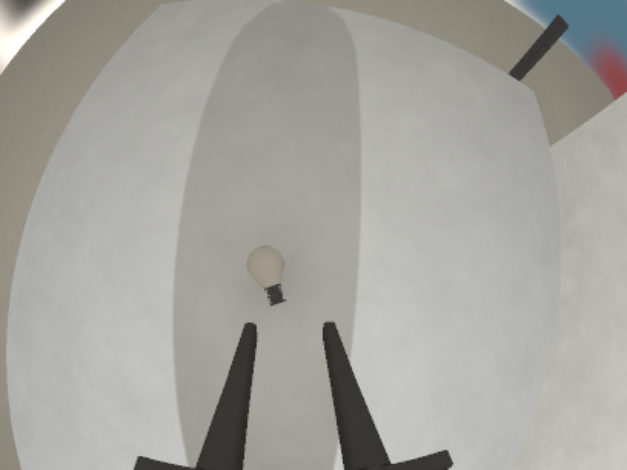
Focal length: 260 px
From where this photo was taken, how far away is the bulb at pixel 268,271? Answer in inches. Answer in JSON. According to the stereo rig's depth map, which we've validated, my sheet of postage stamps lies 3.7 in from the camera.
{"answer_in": 7.3}
